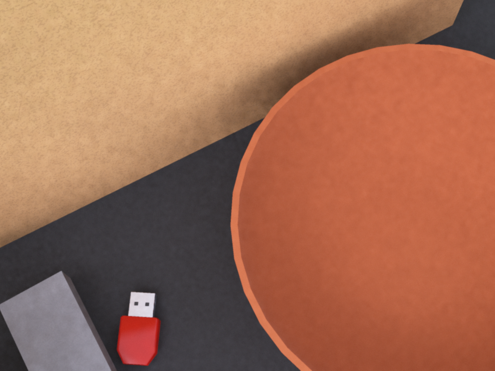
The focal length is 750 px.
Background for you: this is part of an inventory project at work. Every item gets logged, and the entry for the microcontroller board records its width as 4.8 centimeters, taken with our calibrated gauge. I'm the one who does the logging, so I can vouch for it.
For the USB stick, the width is 1.9 centimeters.
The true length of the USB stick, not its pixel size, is 3.4 centimeters.
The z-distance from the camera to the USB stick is 35.7 centimeters.
